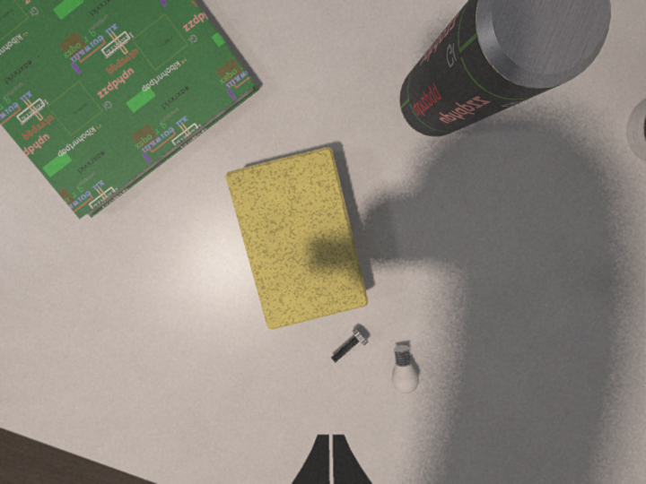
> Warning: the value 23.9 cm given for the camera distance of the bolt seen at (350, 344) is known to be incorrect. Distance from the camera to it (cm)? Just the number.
28.7
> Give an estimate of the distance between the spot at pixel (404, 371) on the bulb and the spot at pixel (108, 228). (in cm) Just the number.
24.2
